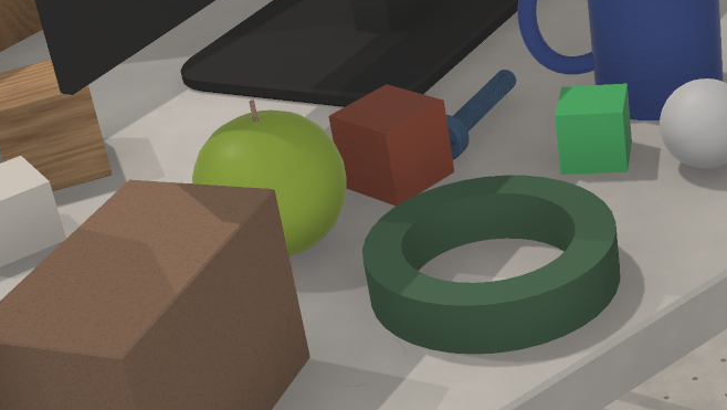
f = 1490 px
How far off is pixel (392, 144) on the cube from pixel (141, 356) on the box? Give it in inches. 9.6
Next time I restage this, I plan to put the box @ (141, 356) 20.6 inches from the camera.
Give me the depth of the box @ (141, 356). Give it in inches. 20.3
